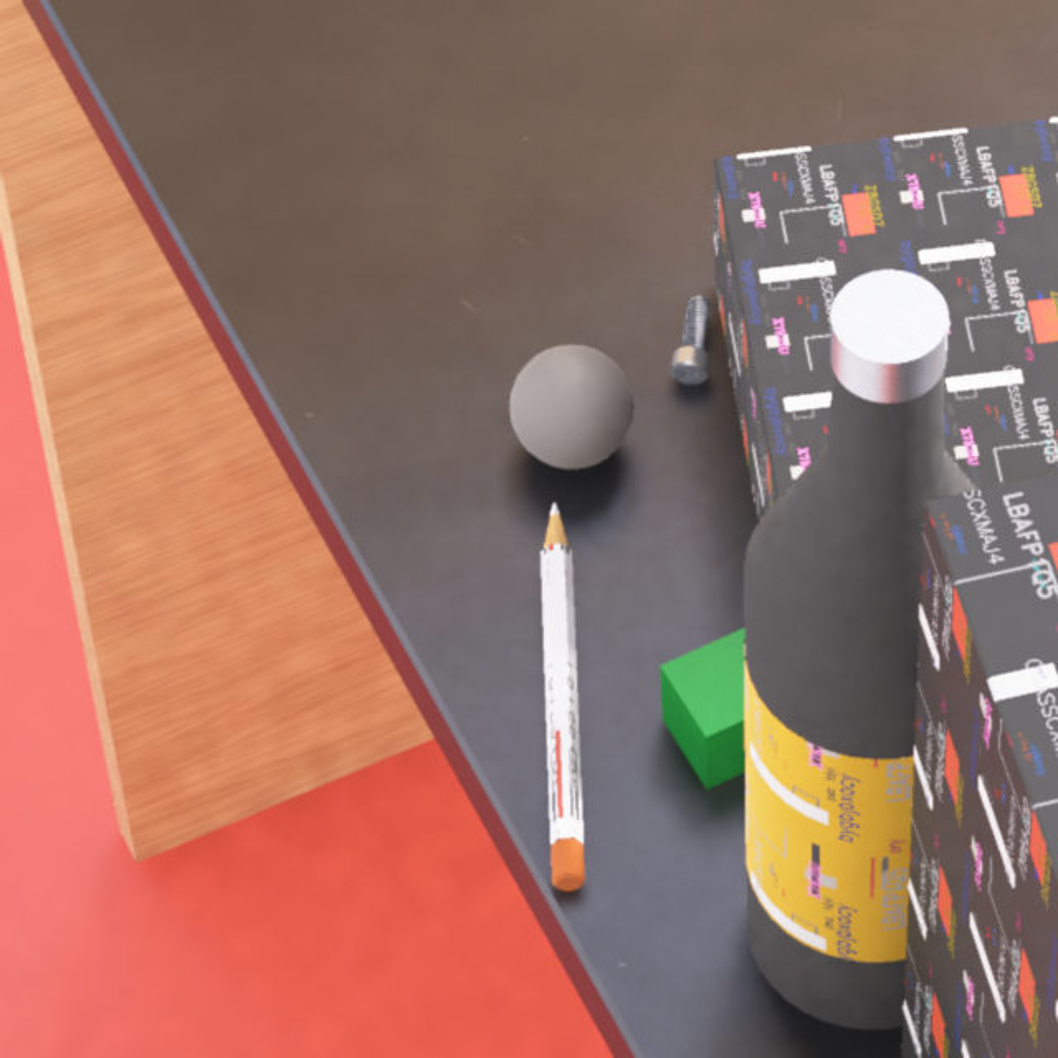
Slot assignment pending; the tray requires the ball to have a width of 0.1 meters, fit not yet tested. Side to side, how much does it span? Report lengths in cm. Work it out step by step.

Depth ≈ 162.6 cm
Opposite edges: (528, 450), (614, 363)
Size in pixels = sqrt((614 - 528)^2 + (450 - 363)^2) = 122 px
Focal length ≈ 5090 px
Actual size = depth * size in pixels / focal length = 162.6 * 122 / 5090 = 3.9 cm
